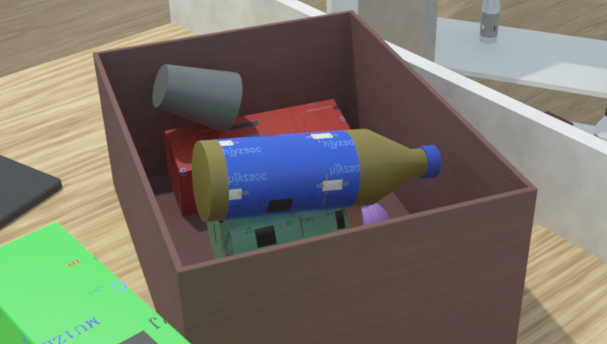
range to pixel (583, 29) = 113.8 inches.
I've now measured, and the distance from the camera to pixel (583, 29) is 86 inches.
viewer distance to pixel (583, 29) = 86 inches.
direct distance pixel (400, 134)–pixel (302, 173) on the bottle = 7.3 inches.
